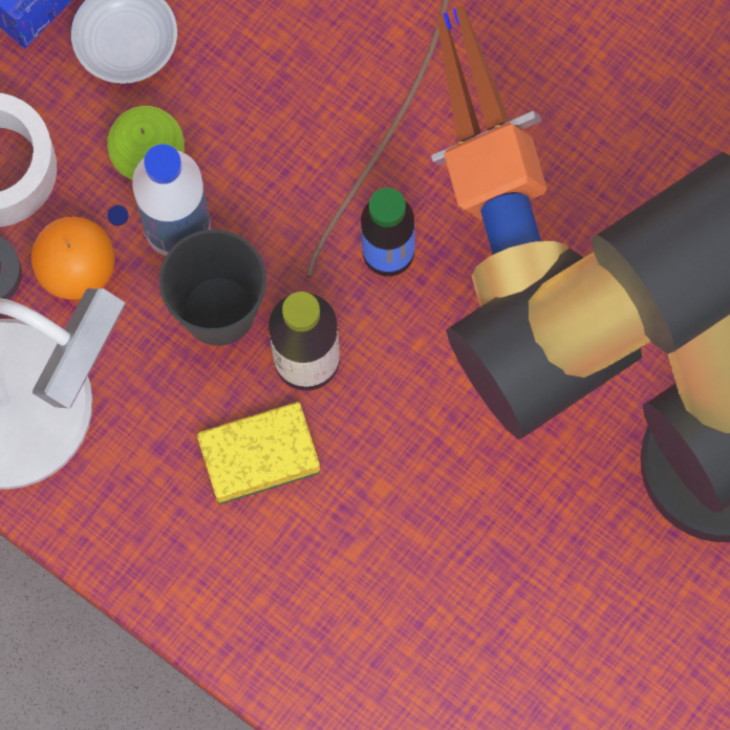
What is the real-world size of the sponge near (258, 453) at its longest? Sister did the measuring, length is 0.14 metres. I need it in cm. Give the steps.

Actual size: about 14.0 cm, as given
There's nothing to calculate: the length is 14.0 cm.
